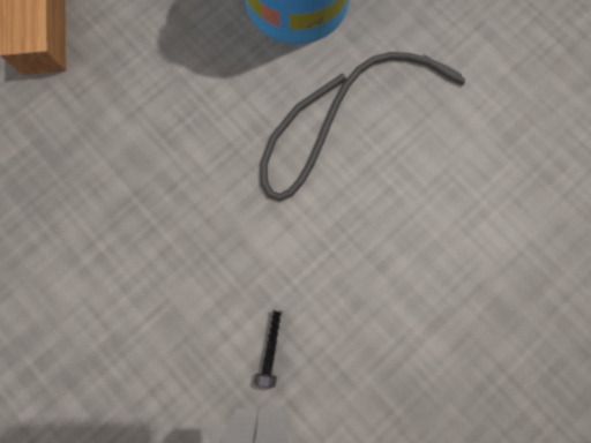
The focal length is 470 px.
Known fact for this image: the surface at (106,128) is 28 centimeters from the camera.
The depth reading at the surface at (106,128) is 28 centimeters.
